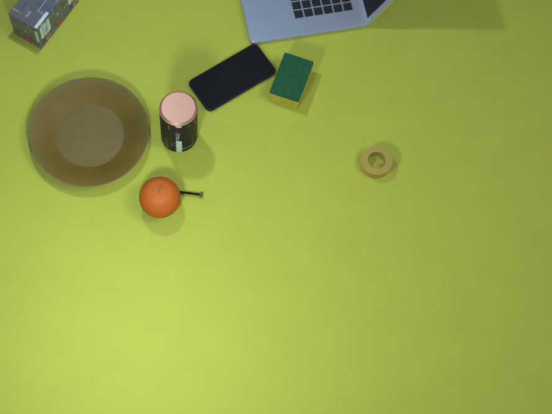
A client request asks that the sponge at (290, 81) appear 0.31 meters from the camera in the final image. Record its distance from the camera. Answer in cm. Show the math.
Physical size ~ 9.4 cm
Edges: (281, 104), (299, 57)
Size in the image = sqrt((299 - 281)**2 + (104 - 57)**2) = 50 px
Focal length ~ 1060 px
Depth = focal length * physical size / size in the image = 1060 * 9.4 / 50 = 199.3 cm
